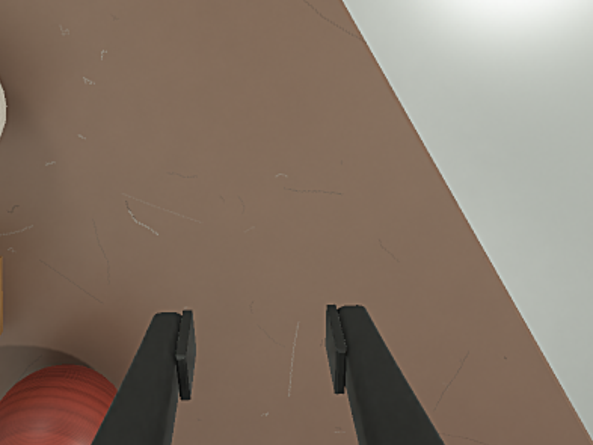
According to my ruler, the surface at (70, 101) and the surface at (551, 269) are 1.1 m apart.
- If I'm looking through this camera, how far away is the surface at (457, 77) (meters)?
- ~0.924 m.
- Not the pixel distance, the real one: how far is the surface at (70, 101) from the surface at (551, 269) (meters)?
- 1.1 m.
